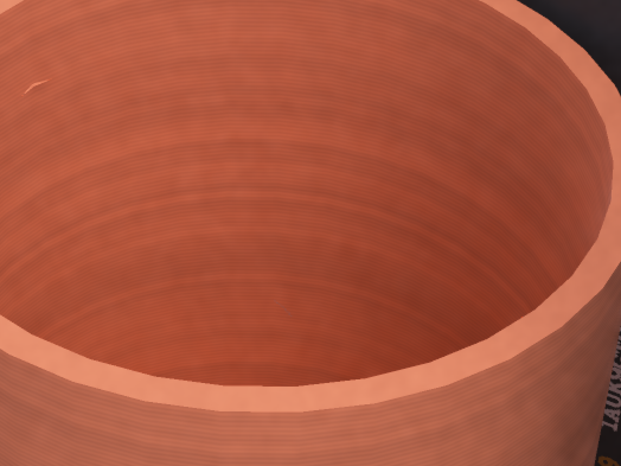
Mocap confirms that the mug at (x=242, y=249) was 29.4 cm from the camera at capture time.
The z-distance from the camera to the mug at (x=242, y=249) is 29.4 cm.
